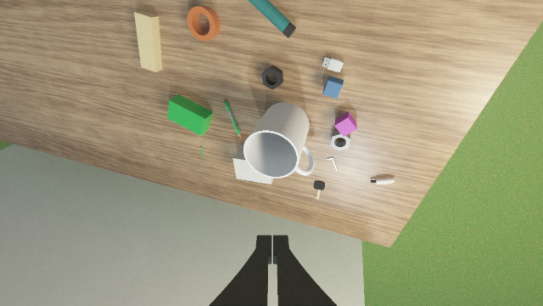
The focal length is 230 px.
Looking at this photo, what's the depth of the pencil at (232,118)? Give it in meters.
Looks like 0.459 metres.

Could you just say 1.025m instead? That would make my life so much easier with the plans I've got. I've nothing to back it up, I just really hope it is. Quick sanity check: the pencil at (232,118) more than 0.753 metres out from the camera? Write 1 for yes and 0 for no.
0

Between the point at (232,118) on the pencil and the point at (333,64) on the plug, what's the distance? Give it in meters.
roughly 0.215 metres

